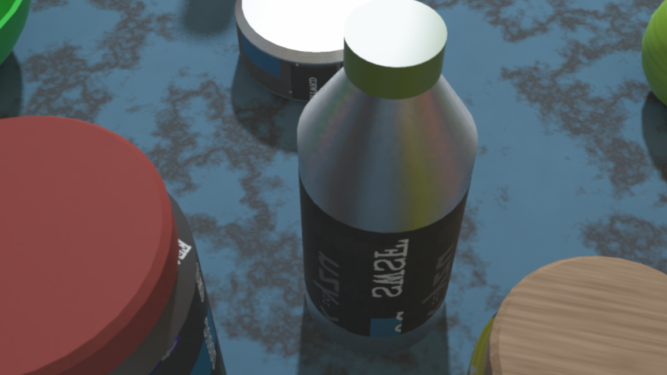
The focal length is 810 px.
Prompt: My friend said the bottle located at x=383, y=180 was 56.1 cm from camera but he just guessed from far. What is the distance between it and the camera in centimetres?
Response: 24.9 cm from the camera.

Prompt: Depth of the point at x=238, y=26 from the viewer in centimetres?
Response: Depth: 41 cm.

